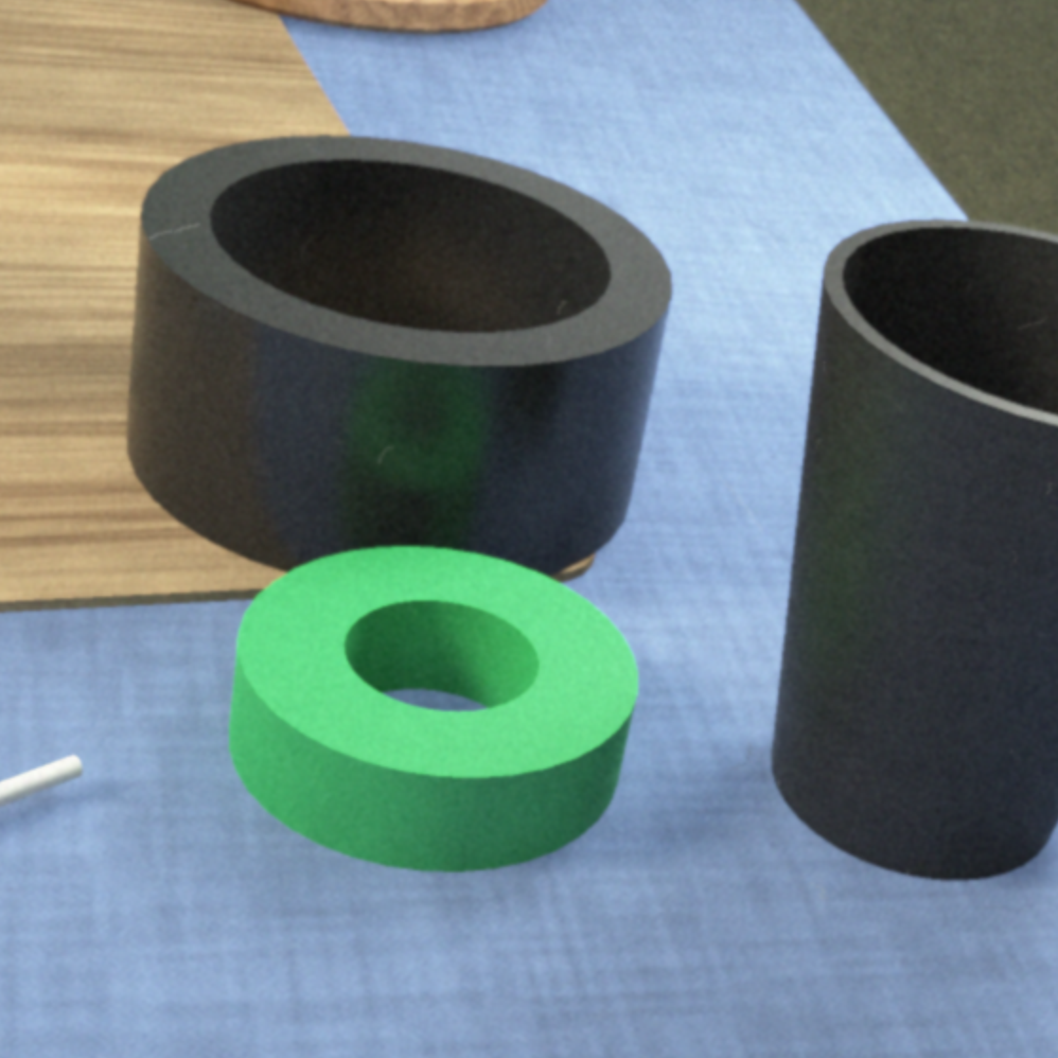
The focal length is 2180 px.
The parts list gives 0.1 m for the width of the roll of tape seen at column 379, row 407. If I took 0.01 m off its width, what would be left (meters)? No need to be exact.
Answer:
0.09
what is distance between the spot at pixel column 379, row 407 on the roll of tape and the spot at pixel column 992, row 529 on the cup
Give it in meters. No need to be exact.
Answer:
0.13
